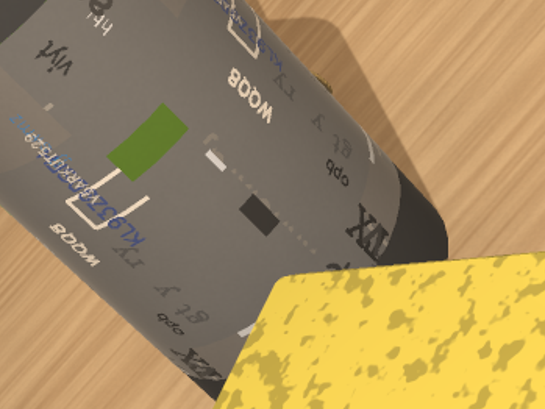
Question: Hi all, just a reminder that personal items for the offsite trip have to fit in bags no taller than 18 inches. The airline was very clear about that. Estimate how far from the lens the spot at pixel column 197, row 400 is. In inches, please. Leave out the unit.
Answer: 13.7

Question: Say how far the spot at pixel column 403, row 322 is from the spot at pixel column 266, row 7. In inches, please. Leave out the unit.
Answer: 7.4

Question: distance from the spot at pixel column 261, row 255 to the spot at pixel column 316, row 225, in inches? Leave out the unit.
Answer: 0.4

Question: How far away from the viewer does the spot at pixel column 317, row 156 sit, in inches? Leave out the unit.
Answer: 12

